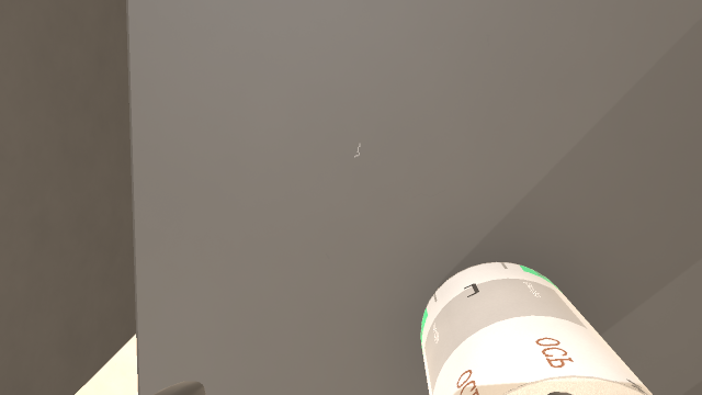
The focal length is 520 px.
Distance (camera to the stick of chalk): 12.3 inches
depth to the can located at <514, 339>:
6.9 inches
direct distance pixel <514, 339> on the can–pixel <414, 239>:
3.4 inches
